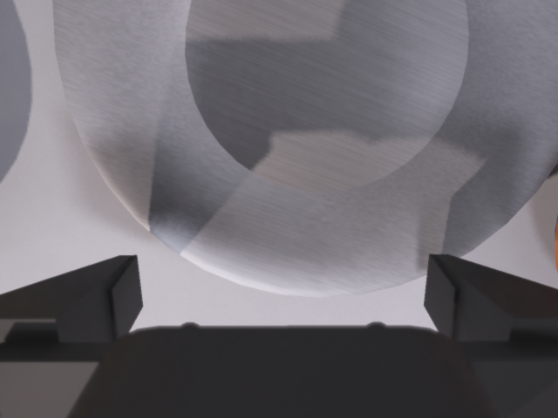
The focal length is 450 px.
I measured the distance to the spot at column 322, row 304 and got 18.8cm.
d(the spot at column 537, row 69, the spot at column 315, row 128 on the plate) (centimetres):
7.3
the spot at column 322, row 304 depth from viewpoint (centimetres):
18.8
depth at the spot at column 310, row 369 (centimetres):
7.2
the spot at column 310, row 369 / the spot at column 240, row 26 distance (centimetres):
11.5
